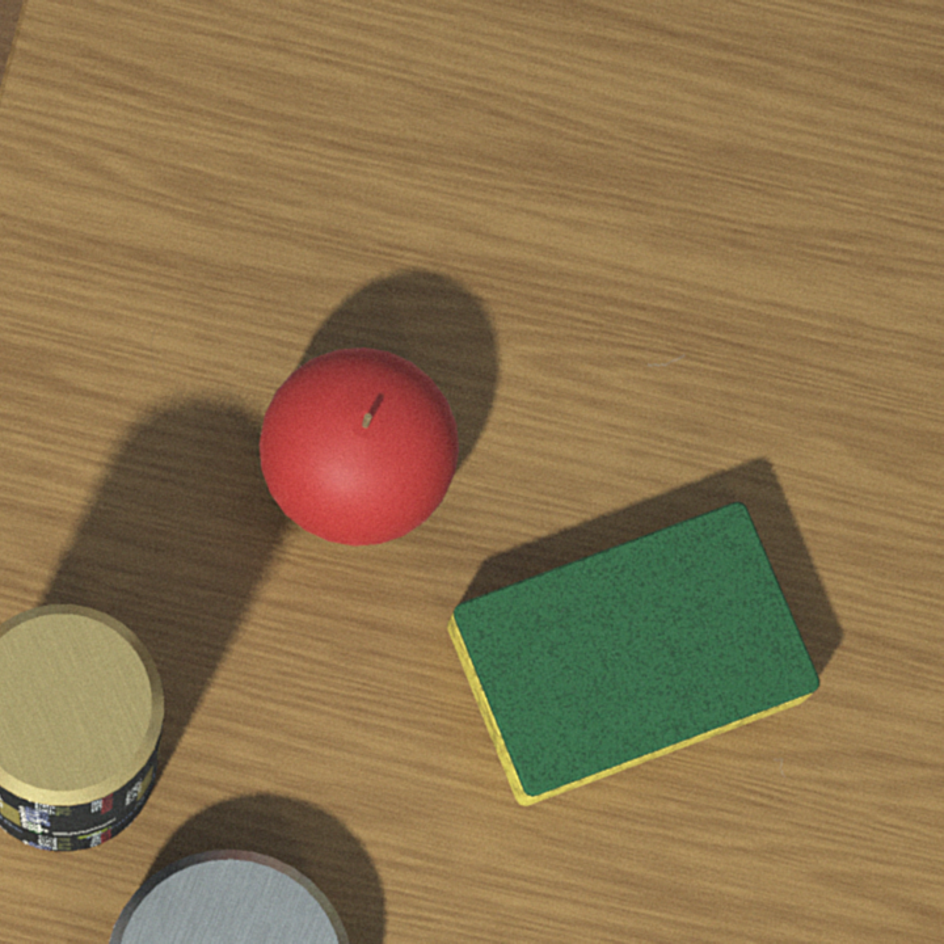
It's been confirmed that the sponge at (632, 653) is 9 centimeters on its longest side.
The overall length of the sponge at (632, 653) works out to 9 centimeters.
